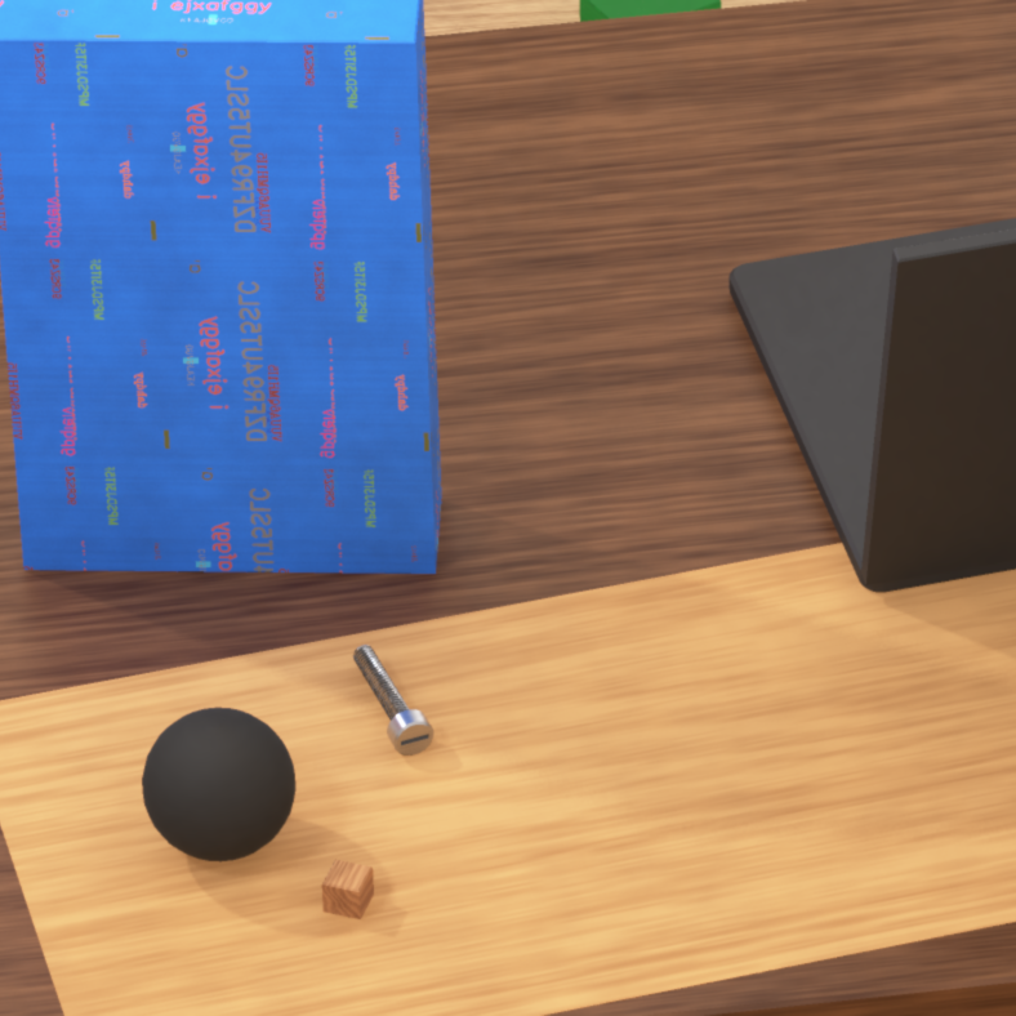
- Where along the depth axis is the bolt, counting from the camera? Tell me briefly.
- About 3.54 m.
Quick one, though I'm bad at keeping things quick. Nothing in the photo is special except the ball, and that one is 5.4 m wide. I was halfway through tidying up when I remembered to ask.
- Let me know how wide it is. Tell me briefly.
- I think there's been a mix-up: it looks like 0.07 m, not 5.4 m.
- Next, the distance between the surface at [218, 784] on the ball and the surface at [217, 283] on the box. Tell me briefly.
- That's roughly 0.24 m.
